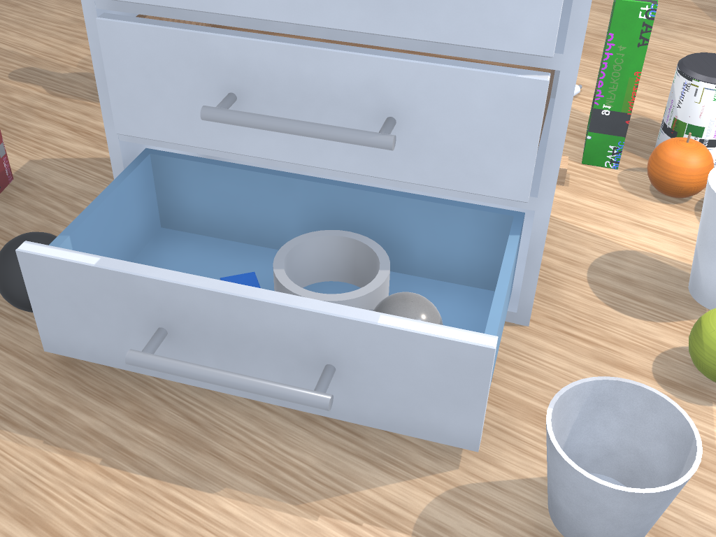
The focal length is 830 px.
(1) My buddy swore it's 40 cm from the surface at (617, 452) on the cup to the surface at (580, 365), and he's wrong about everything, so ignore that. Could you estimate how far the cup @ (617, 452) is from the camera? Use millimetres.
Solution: About 559 millimetres
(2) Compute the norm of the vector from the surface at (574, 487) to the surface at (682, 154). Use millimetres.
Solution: About 454 millimetres
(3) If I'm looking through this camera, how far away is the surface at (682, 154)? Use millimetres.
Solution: About 824 millimetres
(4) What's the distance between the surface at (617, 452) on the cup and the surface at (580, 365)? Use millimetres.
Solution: About 113 millimetres
